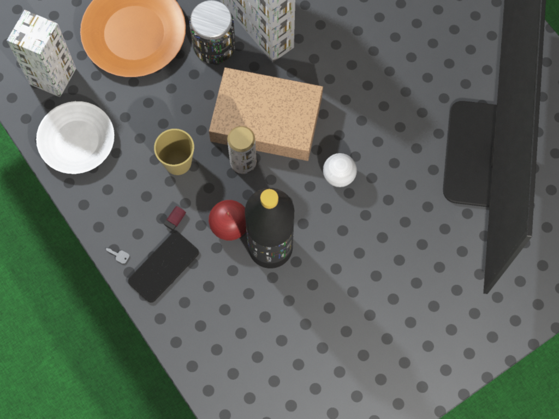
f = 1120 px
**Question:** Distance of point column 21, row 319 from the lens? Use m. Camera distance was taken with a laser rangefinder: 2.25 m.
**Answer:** From what you told me, 2.25 metres.

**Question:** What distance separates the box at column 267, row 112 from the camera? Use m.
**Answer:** 1.78 metres from the camera.

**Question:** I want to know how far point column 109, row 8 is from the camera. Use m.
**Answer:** Depth: 1.88 metres.

